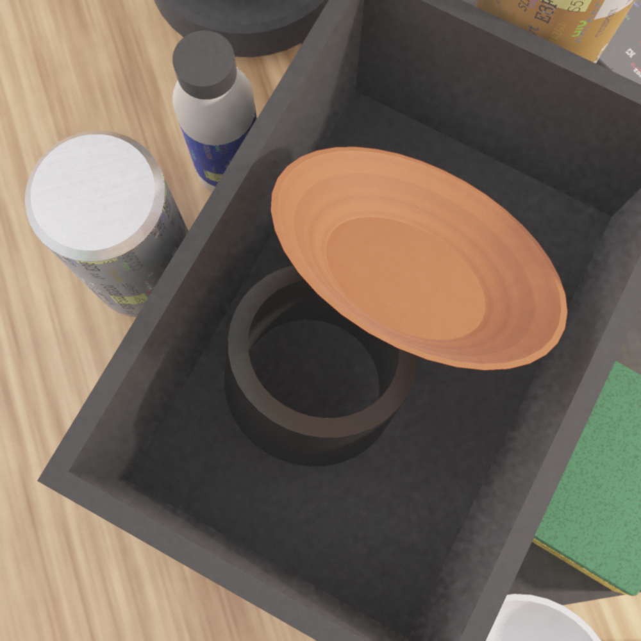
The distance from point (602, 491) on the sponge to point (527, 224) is 0.167m.
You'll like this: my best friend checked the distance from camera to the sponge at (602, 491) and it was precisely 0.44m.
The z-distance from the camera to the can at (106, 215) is 0.375m.
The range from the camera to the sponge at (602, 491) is 0.44m.
